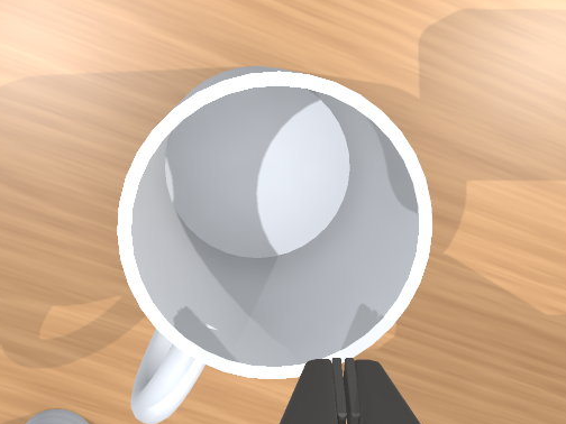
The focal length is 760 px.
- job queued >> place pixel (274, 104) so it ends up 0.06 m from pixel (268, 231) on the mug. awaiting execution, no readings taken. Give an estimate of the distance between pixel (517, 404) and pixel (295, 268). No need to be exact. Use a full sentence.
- A straight line from pixel (517, 404) to pixel (295, 268) would be 0.11 m long.
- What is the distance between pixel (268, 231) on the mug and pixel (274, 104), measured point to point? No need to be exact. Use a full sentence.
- In the real scene, pixel (268, 231) on the mug and pixel (274, 104) are separated by 0.04 m, point to point.
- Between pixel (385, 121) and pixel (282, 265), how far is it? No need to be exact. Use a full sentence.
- Pixel (282, 265) and pixel (385, 121) are 0.1 m apart.
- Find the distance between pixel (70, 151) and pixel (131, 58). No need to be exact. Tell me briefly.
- Straight-line distance, pixel (70, 151) to pixel (131, 58): 0.04 m.
